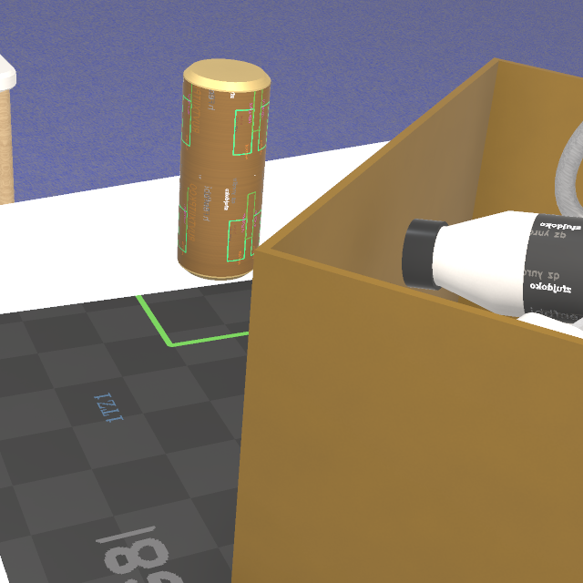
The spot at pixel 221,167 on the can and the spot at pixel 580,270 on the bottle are 0.31 metres apart.
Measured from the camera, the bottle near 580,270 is 0.44 metres away.
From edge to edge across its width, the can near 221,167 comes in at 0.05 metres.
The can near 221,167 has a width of 0.05 metres.
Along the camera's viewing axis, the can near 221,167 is 0.66 metres out.
